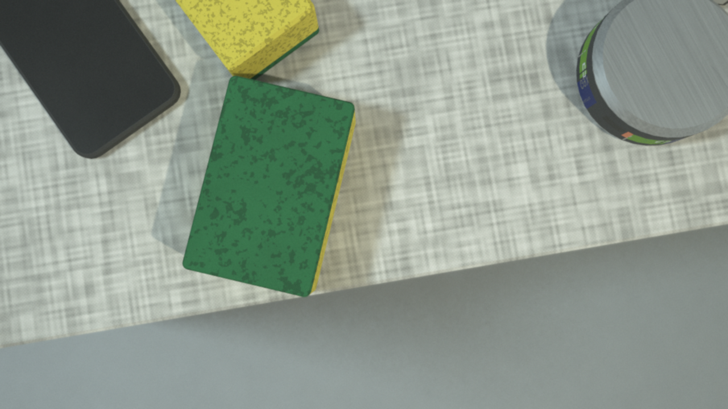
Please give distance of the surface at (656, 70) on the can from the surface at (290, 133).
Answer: 20 cm
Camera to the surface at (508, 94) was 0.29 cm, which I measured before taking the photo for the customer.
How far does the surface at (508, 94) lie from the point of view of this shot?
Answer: I think there's been a mix-up: it looks like 36.8 cm, not 0.29 cm.
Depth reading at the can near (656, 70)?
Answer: 33.3 cm
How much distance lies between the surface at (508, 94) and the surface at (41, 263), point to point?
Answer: 29.3 cm
